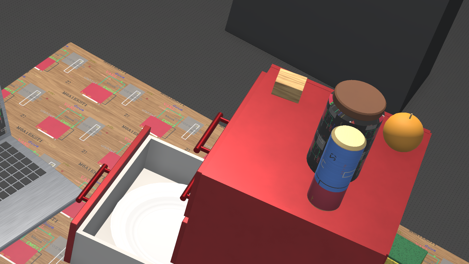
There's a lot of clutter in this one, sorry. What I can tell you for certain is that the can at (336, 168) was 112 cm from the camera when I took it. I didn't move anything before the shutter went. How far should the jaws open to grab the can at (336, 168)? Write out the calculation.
Distance from the camera = 112.0 cm, as given
Endpoints: (320, 161), (352, 175)
Apparent size = √((352 - 320)² + (175 - 161)²) = 35 px
Focal length ≈ 980 px
True size = distance from the camera × apparent size / focal length = 112.0 × 35 / 980 = 4.0 cm
